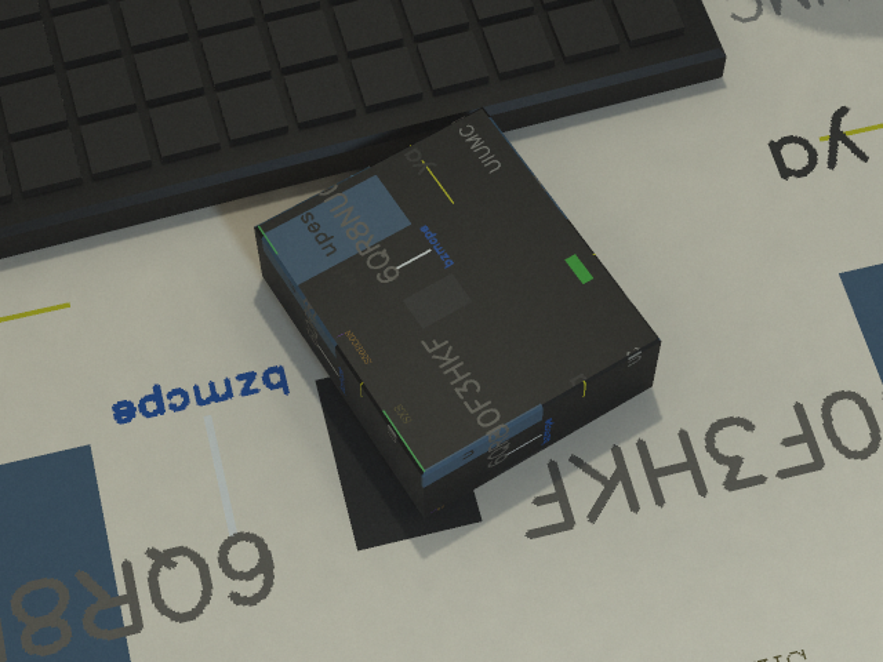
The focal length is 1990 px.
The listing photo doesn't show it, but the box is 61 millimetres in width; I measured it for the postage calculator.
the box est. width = 61 millimetres
